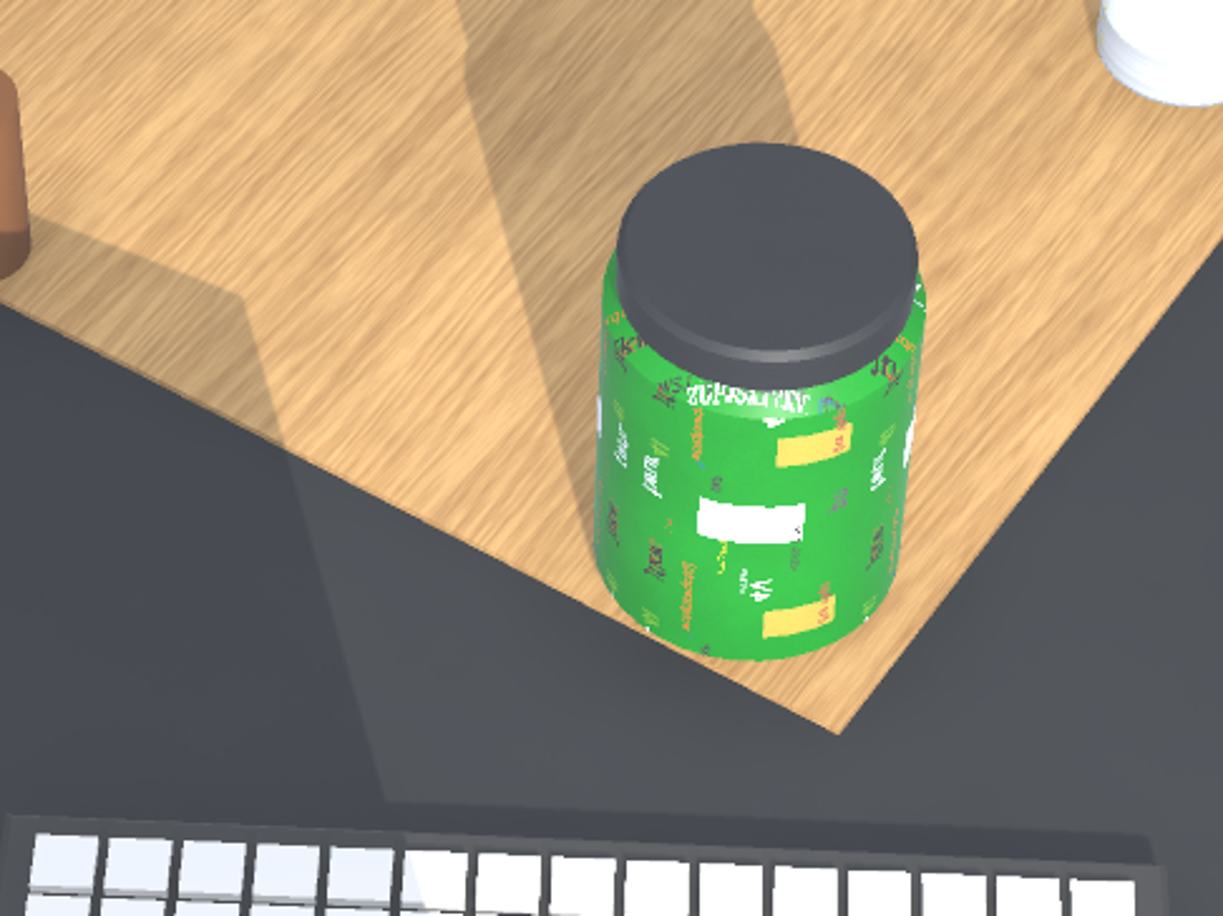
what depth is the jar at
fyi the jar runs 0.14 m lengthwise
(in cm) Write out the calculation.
Physical size ≈ 14.0 cm, as given
Opposite edges: (749, 661), (770, 145)
Apparent size = √((770 - 749)² + (661 - 145)²) = 516 px
Focal length ≈ 4800 px
Distance = focal length × physical size / apparent size = 4800 × 14.0 / 516 = 130.2 cm
